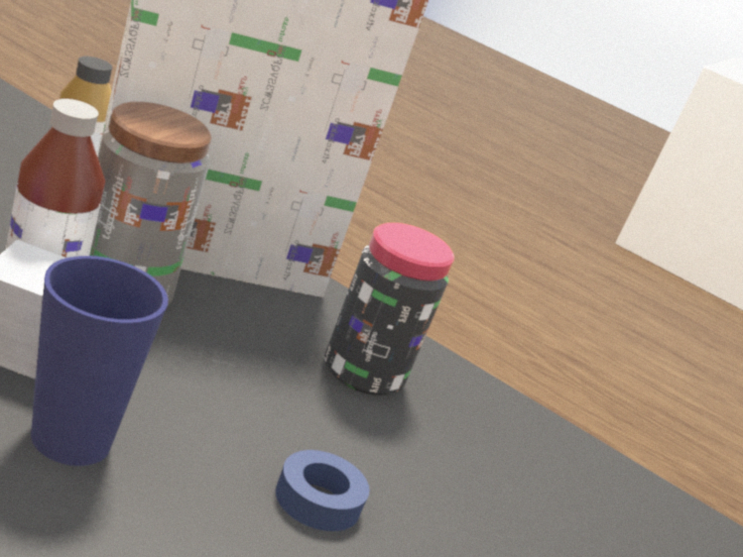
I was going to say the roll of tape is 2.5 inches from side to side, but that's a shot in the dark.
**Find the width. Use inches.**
approximately 2.2 inches

